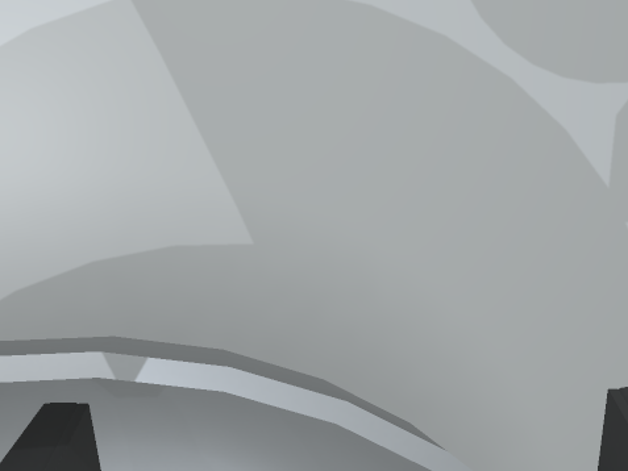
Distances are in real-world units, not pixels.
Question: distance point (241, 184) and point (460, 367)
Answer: Estimated: 6cm.

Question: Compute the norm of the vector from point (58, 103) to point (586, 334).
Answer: The distance is about 11.7cm.

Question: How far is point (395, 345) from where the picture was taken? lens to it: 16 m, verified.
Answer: That 16 m doesn't fit this picture. I'd estimate 16.4cm.

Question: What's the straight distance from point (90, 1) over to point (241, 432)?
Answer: I get 8.3cm.

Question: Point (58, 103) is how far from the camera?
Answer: I'd estimate 14.9cm.

